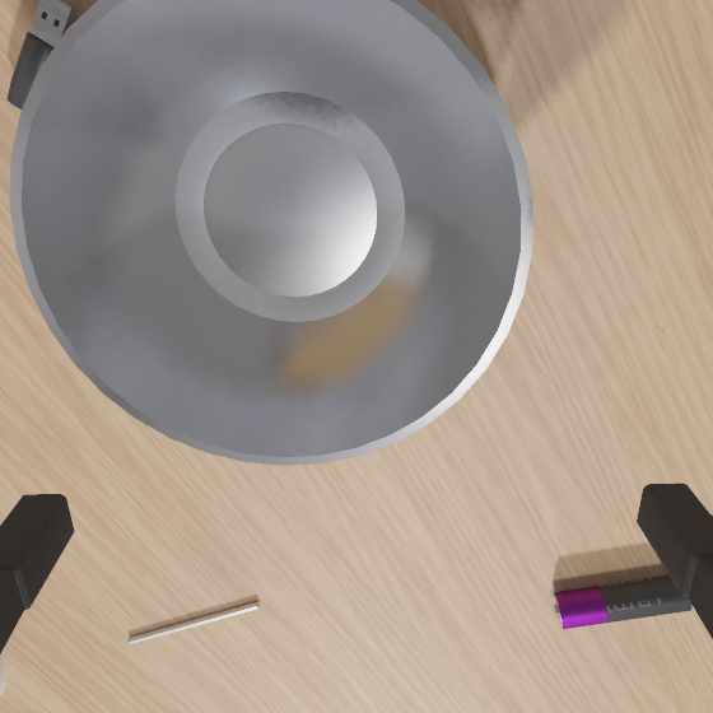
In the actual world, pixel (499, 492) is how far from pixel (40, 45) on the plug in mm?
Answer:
210
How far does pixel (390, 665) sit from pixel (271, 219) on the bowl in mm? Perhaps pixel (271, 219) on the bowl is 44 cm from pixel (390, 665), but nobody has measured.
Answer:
208
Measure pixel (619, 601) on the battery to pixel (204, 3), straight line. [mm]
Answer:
250
